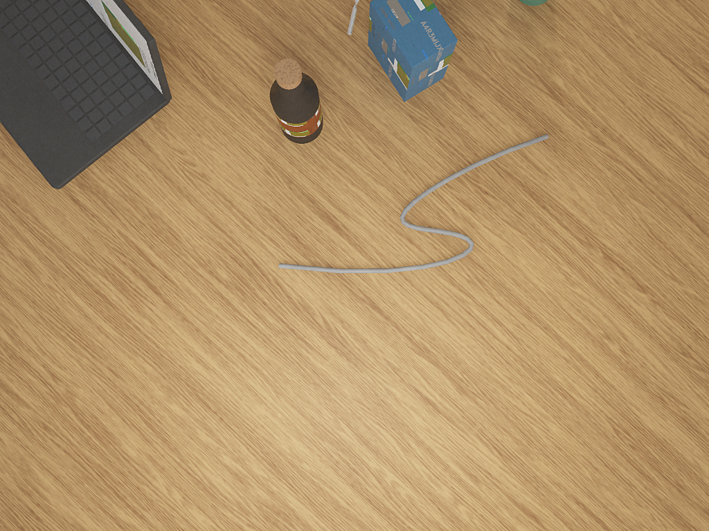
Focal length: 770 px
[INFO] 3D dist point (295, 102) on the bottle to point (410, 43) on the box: 158 millimetres
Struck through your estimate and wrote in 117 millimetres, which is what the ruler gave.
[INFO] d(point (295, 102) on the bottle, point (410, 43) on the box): 117 millimetres
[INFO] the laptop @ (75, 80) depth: 799 millimetres
